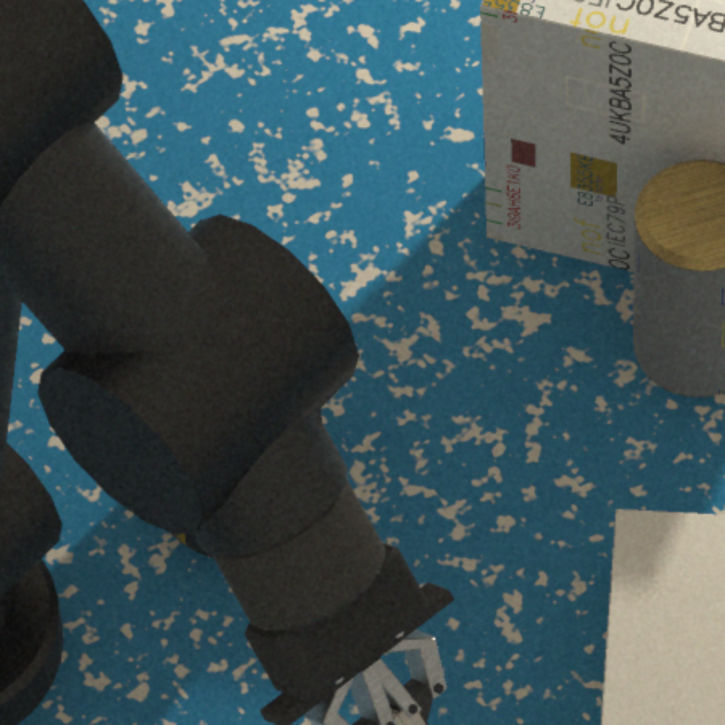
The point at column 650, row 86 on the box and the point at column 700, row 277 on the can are 0.1 m apart.
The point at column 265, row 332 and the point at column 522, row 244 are 0.57 m apart.
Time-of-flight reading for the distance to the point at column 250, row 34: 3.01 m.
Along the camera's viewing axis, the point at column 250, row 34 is 3.01 m out.
